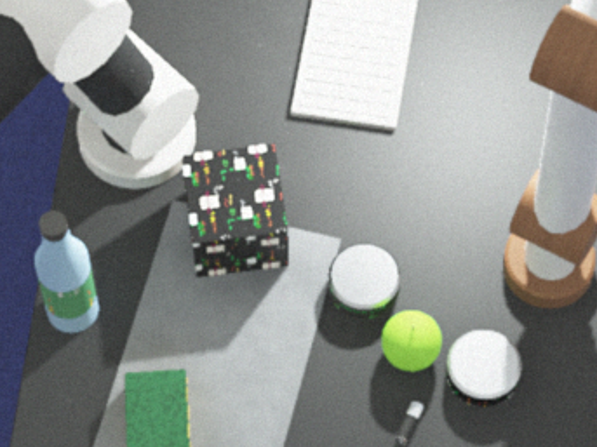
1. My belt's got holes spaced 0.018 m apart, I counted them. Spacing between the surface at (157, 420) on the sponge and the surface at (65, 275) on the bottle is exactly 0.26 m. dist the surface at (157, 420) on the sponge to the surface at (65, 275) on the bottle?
The direct distance between the surface at (157, 420) on the sponge and the surface at (65, 275) on the bottle works out to 0.26 m.
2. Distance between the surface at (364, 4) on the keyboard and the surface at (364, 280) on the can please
A string stretched from the surface at (364, 4) on the keyboard to the surface at (364, 280) on the can would measure 0.52 m.
